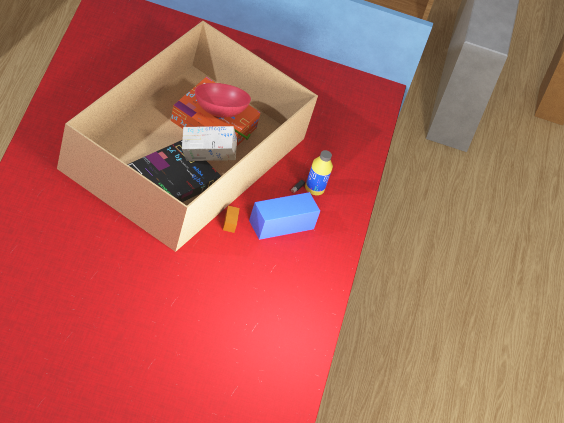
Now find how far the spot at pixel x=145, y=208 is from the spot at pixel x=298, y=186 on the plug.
48 centimetres
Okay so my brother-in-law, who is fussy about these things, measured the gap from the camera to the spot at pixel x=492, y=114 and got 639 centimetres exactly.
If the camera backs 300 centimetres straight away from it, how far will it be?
939 centimetres
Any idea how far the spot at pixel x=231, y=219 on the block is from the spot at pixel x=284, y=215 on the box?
14 centimetres
